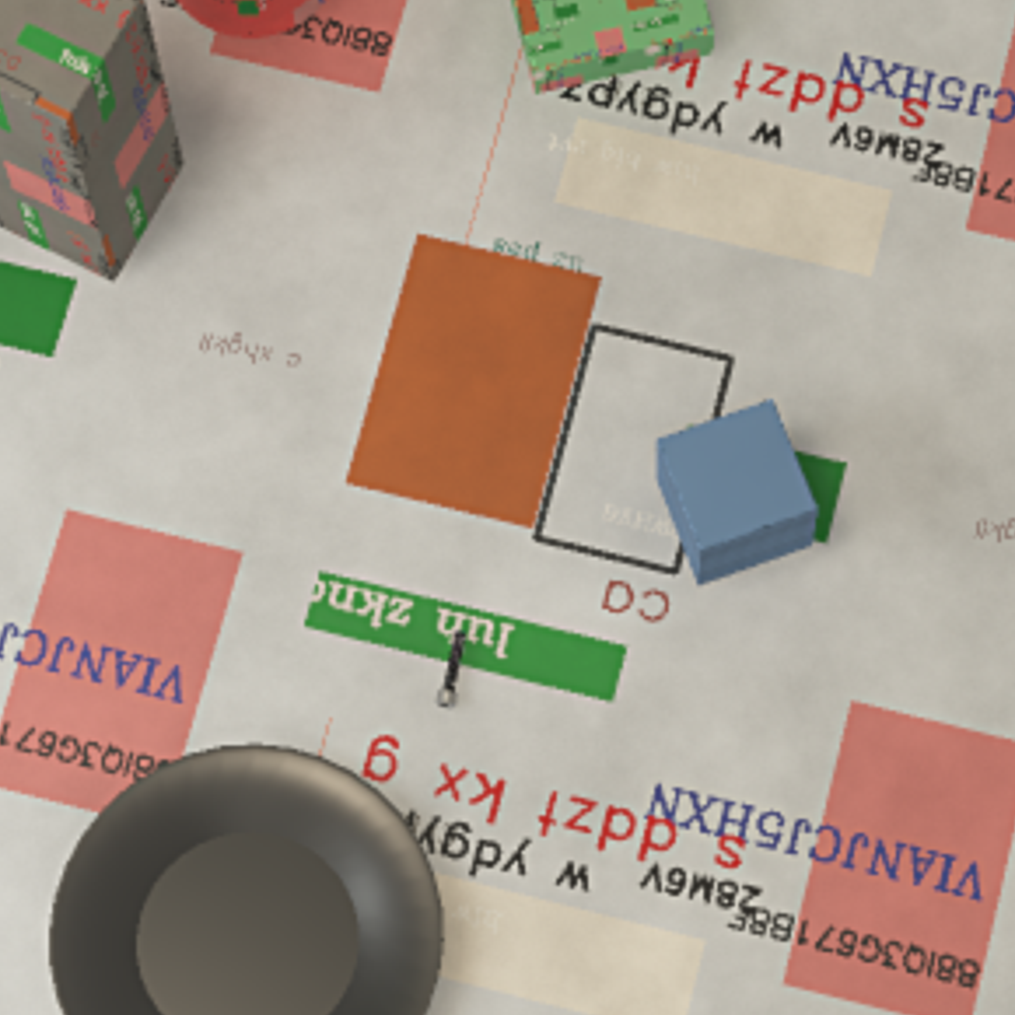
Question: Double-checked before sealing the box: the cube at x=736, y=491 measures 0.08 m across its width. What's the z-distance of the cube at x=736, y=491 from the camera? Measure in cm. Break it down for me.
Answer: Physical size ~ 8.0 cm, as given
Endpoints: (673, 514), (798, 469)
Size in pixels = sqrt((798 - 673)**2 + (514 - 469)**2) = 133 px
Focal length ~ 4360 px
Depth = focal length * physical size / size in pixels = 4360 * 8.0 / 133 = 262.3 cm
